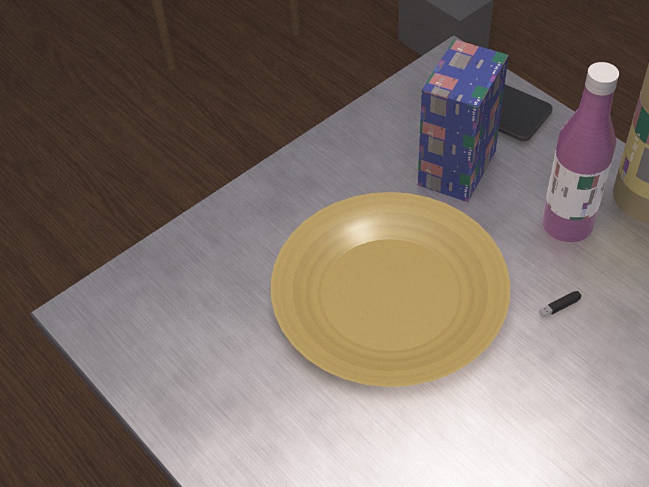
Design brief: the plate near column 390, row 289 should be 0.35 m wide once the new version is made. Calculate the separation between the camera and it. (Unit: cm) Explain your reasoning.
Real size ≈ 26.0 cm
Edge pixels: (271, 289), (510, 289)
Size in the image = 510 - 271 = 239 px
Focal length ≈ 940 px
Distance = focal length × real size / size in the image = 940 × 26.0 / 239 = 102.3 cm
